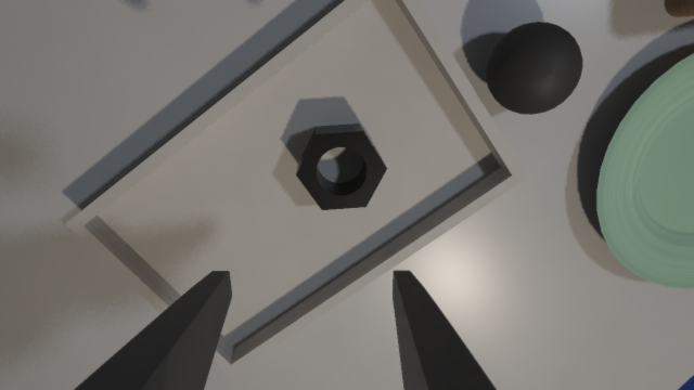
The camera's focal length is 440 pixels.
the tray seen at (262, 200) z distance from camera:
9 inches.
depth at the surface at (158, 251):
10 inches.
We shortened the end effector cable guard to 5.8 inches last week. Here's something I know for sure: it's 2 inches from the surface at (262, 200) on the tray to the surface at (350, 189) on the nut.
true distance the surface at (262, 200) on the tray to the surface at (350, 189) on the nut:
2 inches.
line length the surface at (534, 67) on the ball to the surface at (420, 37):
2 inches.
